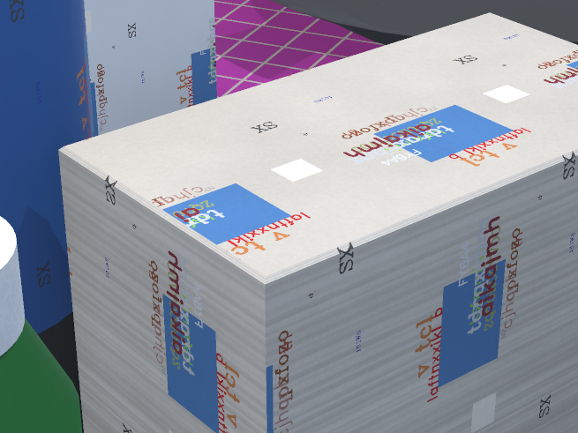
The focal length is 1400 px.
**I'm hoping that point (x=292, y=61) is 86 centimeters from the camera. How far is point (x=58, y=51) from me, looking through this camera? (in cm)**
26.4 cm.

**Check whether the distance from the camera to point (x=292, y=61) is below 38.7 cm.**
nope

